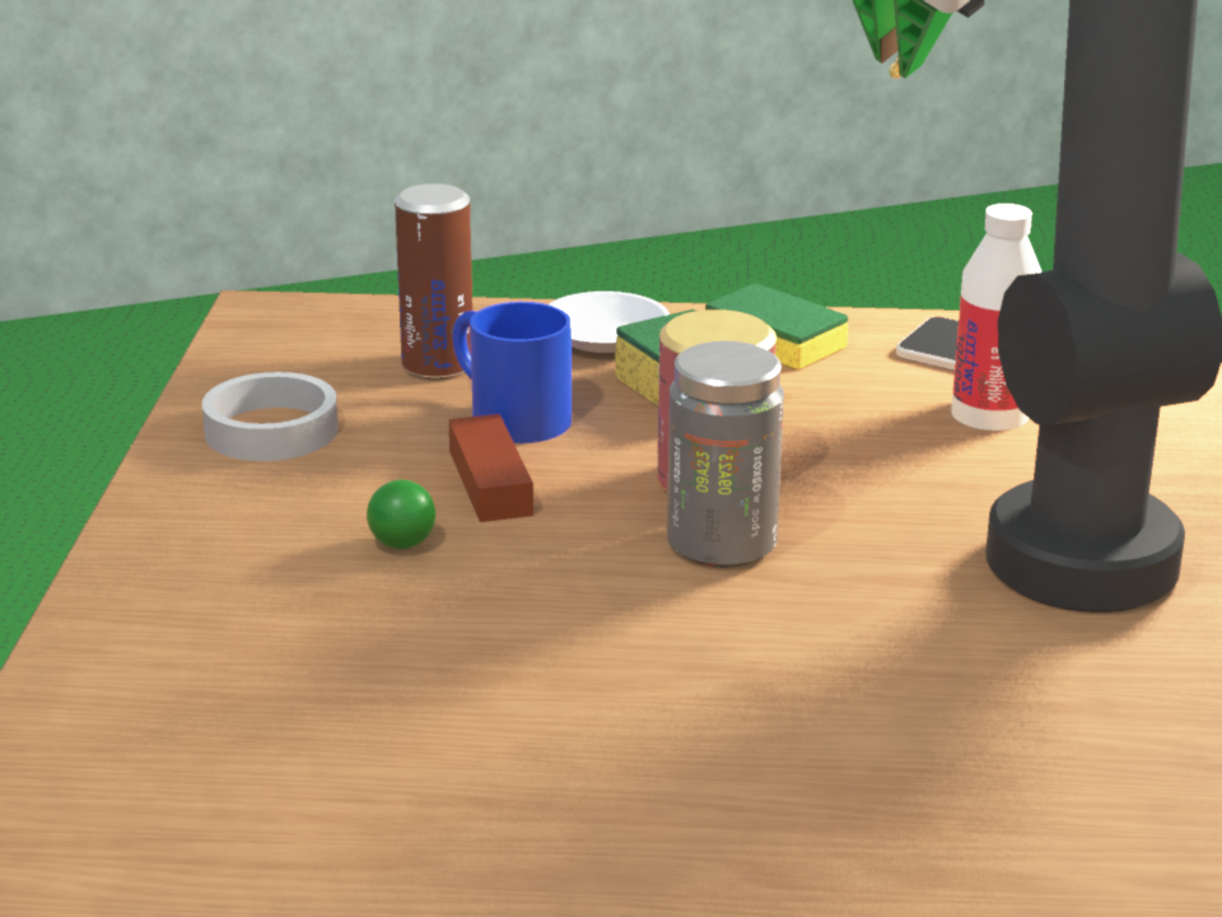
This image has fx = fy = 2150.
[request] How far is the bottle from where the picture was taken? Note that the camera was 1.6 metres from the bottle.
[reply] 1.6 metres
